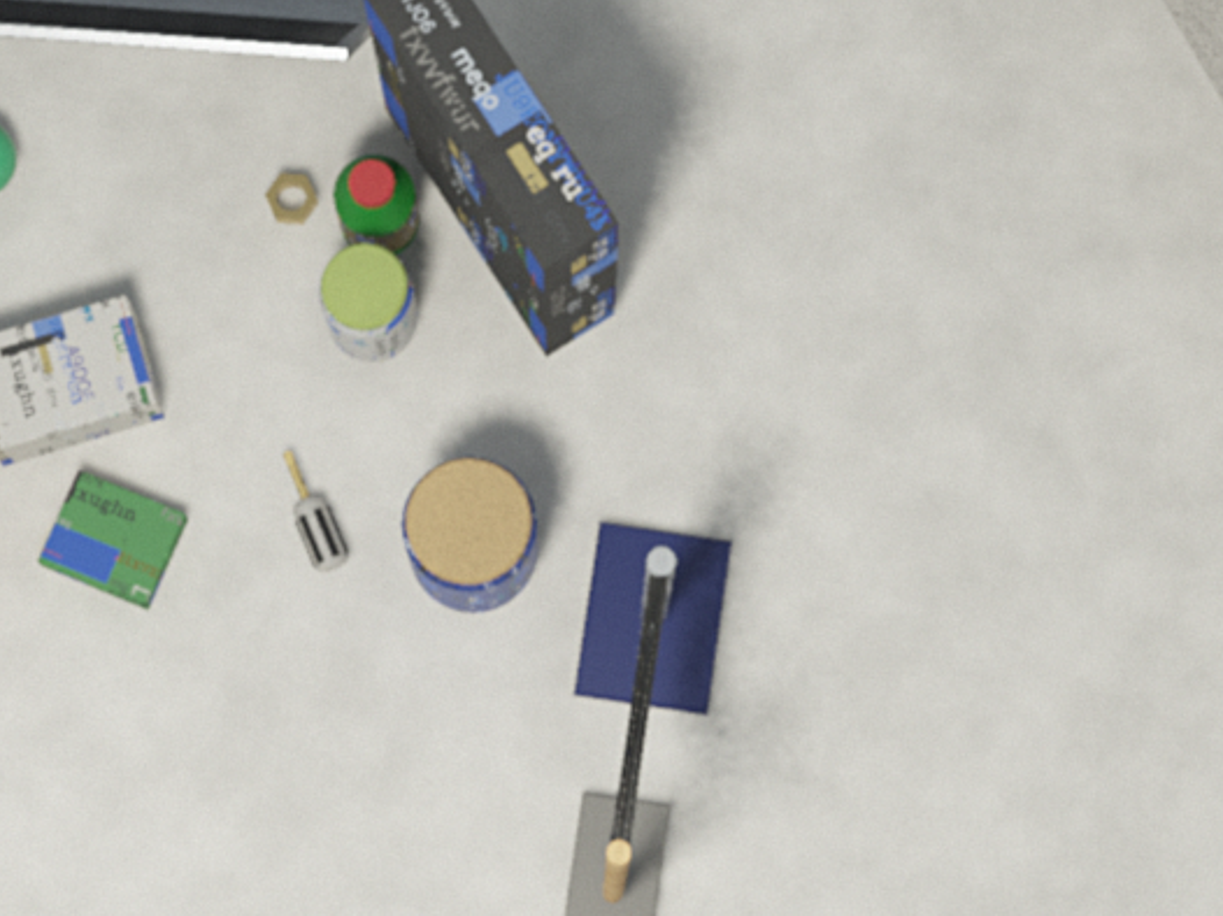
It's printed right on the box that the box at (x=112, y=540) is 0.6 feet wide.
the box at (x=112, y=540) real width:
0.6 feet.
